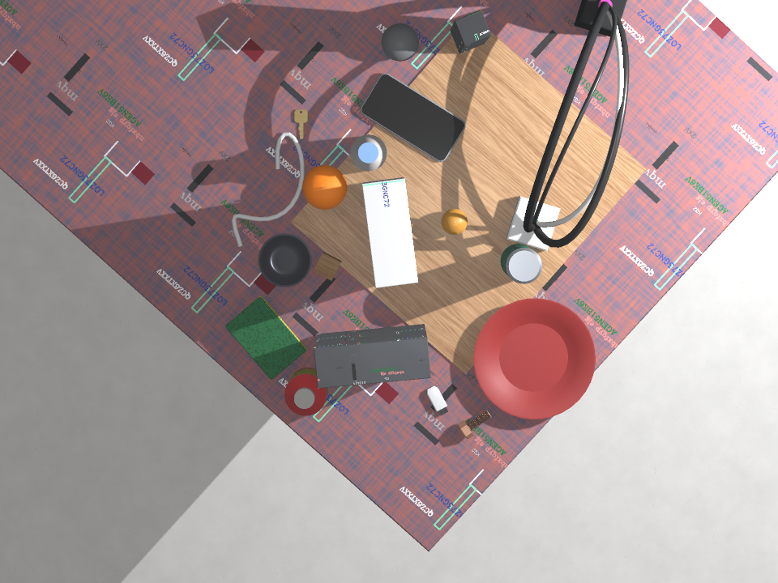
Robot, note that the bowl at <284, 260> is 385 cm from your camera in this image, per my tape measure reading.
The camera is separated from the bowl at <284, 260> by 385 cm.
